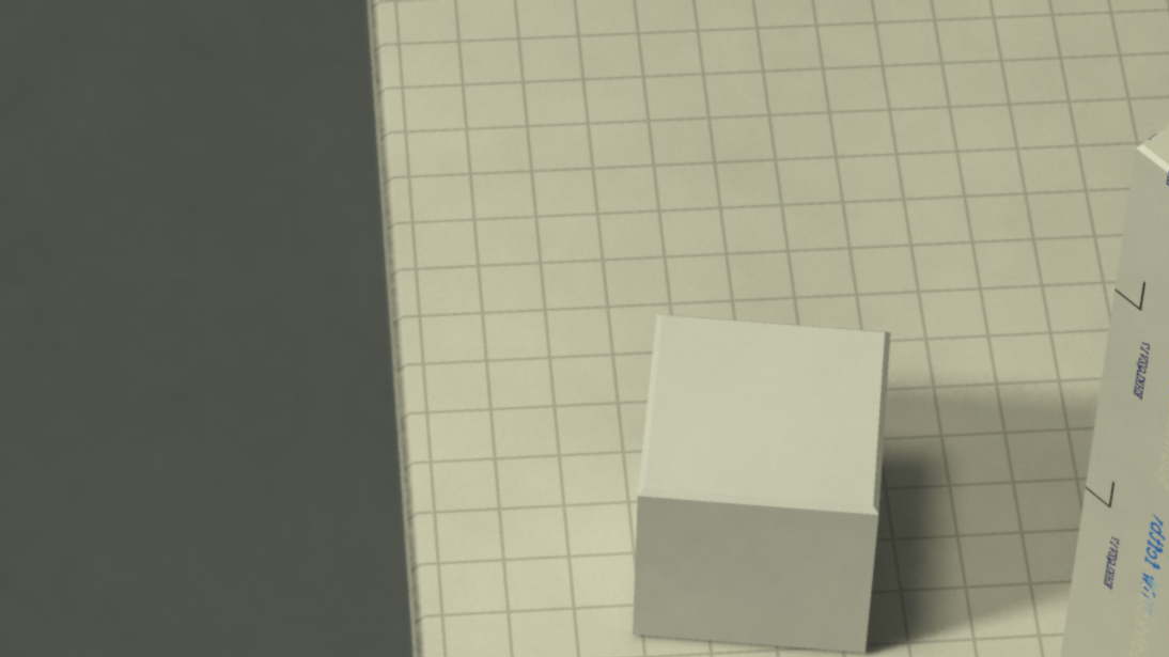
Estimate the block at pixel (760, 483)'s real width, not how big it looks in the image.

1.8 in

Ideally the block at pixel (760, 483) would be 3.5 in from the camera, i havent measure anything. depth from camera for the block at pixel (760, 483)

37.2 in

